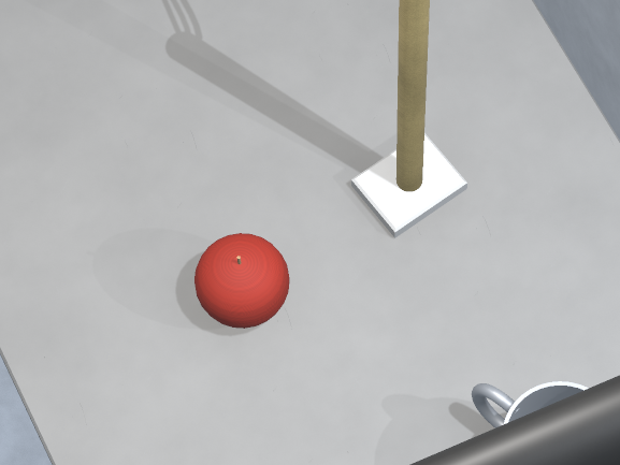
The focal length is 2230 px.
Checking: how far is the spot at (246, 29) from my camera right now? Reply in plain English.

The spot at (246, 29) sits 182.3 cm from the camera.

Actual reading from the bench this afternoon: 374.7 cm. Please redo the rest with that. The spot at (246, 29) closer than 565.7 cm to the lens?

Yep.

